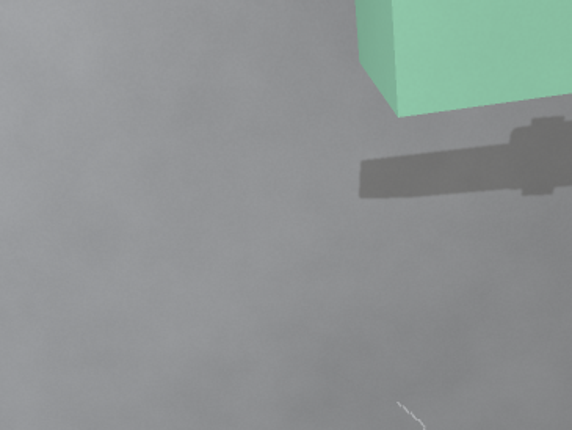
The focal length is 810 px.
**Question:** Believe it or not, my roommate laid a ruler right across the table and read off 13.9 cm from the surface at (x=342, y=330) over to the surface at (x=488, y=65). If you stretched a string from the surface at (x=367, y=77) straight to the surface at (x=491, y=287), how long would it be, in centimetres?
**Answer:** approximately 10 cm

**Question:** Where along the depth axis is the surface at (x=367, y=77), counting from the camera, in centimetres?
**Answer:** approximately 28.4 cm

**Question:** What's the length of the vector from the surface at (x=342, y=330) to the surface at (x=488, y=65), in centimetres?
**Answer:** 13.9 cm

